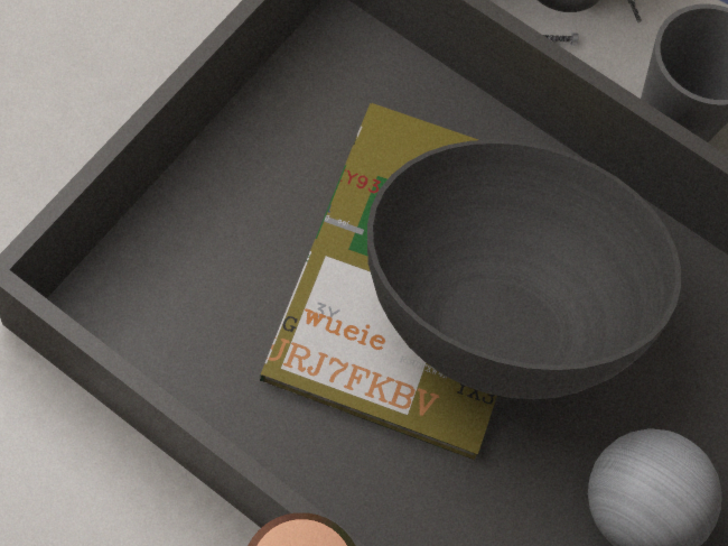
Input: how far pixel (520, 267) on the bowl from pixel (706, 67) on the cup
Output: My estimate is 16.9 centimetres.
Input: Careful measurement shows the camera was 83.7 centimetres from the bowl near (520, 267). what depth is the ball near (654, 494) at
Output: The depth is 74.1 centimetres.
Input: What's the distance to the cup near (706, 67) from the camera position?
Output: It's 88.1 centimetres away.
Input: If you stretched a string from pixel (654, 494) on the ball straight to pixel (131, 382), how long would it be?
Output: It comes to 26.3 centimetres.
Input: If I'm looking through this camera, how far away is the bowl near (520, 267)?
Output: The camera is 83.7 centimetres from the bowl near (520, 267).
